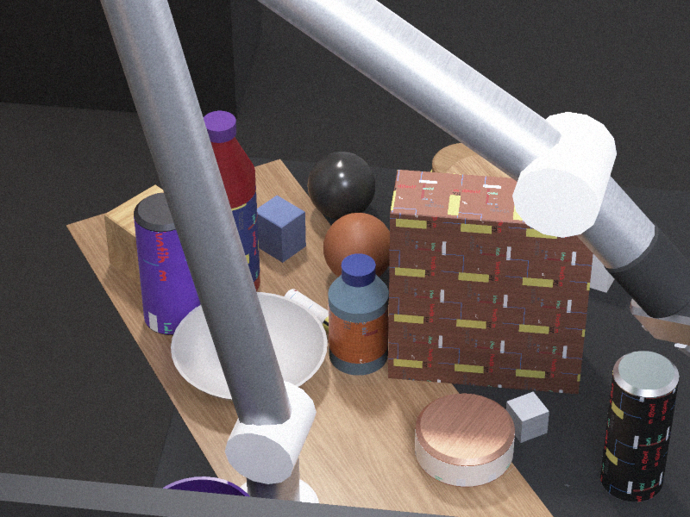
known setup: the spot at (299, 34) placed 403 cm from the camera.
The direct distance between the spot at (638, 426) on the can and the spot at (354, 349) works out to 34 cm.
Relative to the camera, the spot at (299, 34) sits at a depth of 403 cm.
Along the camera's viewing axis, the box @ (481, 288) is 194 cm out.
